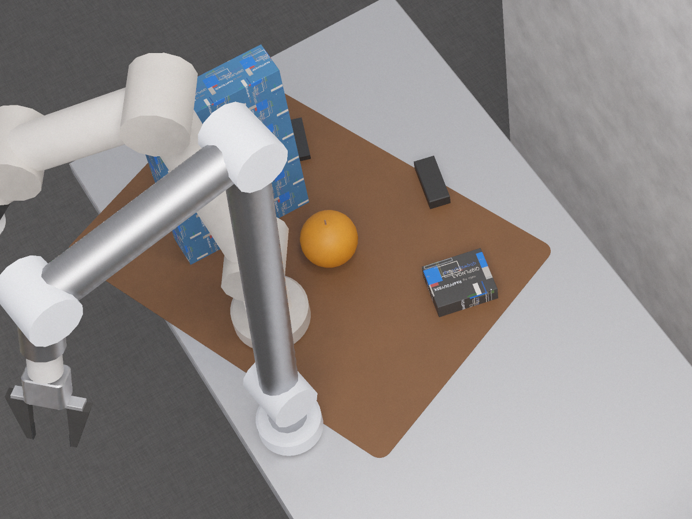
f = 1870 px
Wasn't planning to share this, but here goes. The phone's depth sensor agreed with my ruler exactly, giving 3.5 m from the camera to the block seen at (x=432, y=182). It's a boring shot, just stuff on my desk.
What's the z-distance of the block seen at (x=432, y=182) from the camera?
The depth is 3.5 m.
